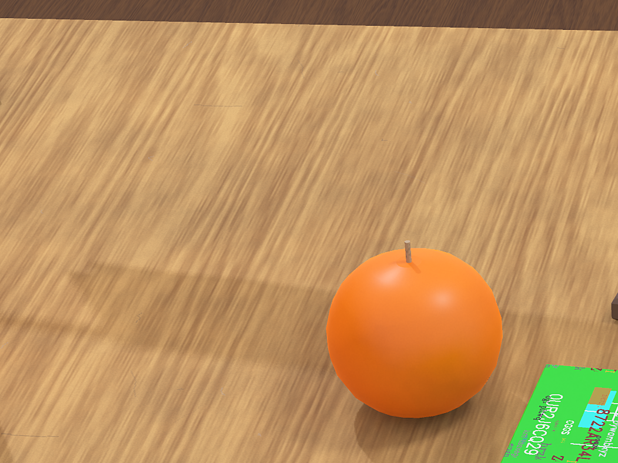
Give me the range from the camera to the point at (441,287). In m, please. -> 1.4 meters
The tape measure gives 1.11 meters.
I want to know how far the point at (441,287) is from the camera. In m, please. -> 1.11 meters
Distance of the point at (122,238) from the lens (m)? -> 1.28 meters
